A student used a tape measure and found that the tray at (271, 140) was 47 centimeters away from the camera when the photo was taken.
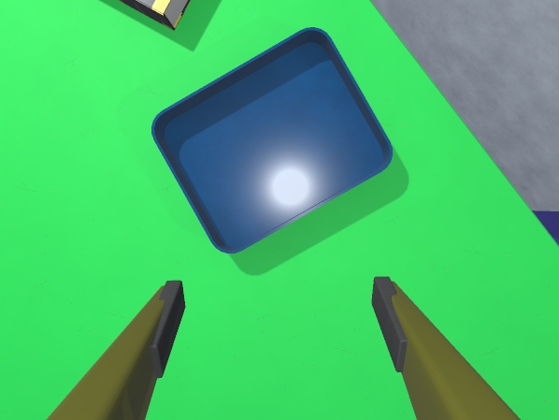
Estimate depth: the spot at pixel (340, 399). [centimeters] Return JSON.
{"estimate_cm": 47.5}

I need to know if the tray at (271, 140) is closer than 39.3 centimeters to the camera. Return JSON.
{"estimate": false}

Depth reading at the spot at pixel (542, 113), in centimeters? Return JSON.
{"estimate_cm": 104.5}

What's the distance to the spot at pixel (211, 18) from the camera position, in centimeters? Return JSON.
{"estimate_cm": 47.5}

